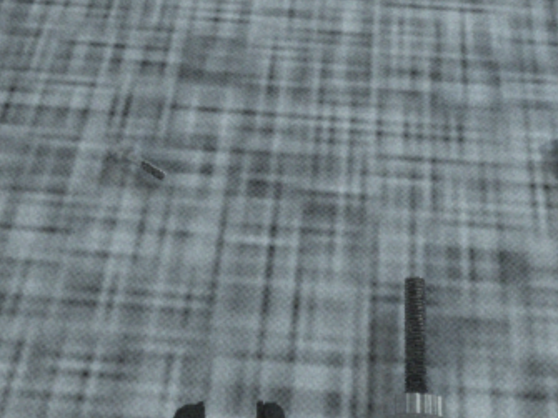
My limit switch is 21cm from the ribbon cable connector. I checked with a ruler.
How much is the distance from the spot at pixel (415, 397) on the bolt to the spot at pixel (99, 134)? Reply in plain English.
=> The direct distance between the spot at pixel (415, 397) on the bolt and the spot at pixel (99, 134) works out to 12.5cm.
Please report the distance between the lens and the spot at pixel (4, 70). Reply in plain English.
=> The spot at pixel (4, 70) has a depth from the camera of 21.8cm.
